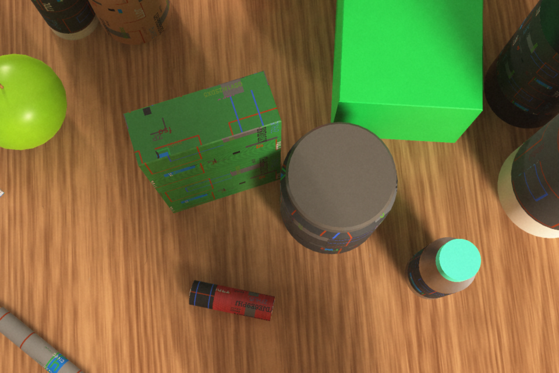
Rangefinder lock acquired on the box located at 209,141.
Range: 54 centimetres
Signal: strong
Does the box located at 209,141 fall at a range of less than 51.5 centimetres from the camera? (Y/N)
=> N
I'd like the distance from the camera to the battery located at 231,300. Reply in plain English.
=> It's 68.2 centimetres away.
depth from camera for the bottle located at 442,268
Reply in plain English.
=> 59 centimetres from the camera.
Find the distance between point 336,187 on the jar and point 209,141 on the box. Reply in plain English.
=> It comes to 11.6 centimetres.
